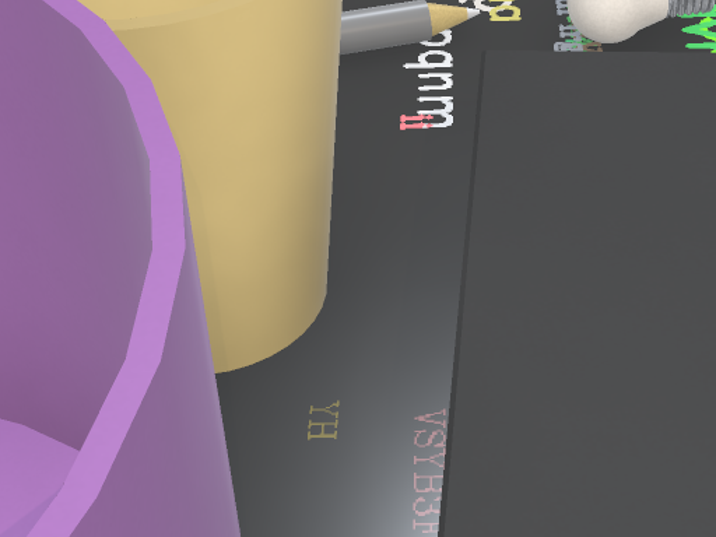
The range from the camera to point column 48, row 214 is 19.4 cm.
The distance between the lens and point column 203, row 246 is 22.5 cm.
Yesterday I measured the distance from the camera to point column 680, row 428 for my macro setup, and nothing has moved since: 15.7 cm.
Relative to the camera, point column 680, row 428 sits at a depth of 15.7 cm.
